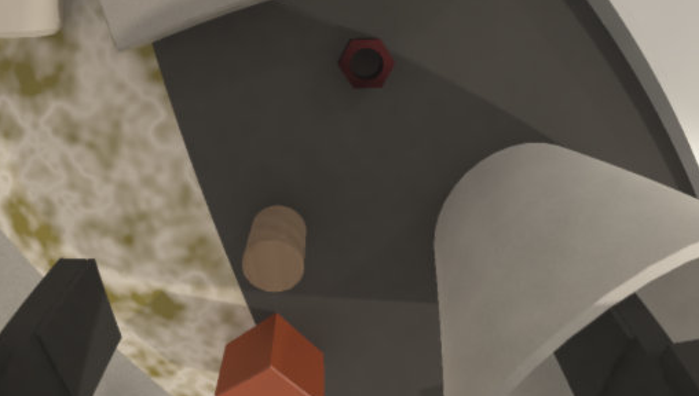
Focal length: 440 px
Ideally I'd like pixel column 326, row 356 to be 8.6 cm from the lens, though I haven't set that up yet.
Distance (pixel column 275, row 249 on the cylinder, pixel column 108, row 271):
7.4 cm
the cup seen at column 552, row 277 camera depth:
6.5 cm
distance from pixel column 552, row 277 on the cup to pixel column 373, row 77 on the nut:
7 cm
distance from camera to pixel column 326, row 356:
16.1 cm
